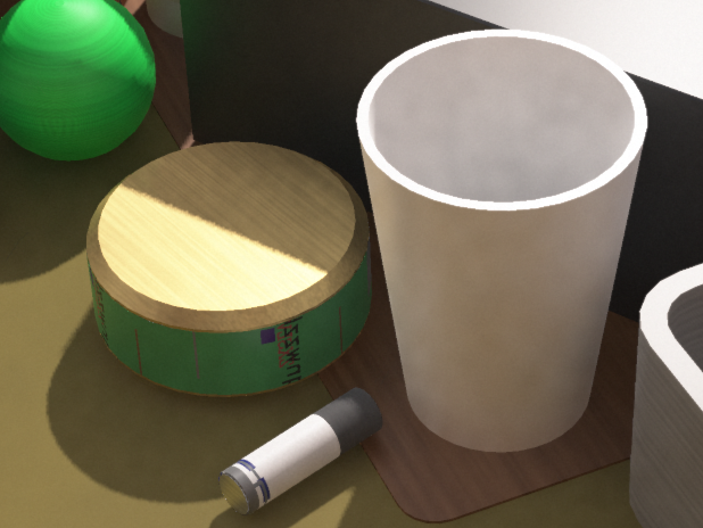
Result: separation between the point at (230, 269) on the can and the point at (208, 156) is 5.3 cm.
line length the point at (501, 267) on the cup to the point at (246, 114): 17.1 cm.
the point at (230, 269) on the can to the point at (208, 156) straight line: 5.3 cm.
